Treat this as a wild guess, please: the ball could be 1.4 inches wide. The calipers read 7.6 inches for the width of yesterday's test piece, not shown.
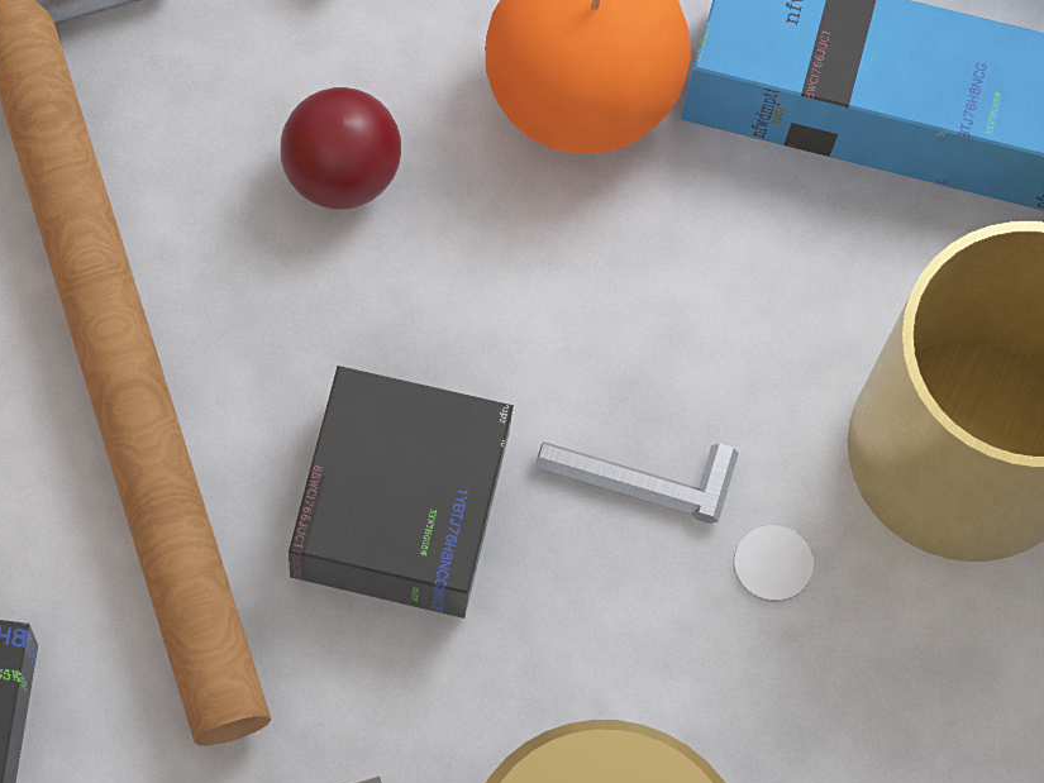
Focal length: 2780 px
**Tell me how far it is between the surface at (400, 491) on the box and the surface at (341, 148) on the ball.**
Somewhere around 4.5 inches.

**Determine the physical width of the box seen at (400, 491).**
The box seen at (400, 491): about 2.2 inches.

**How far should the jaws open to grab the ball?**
The ball: about 1.5 inches.

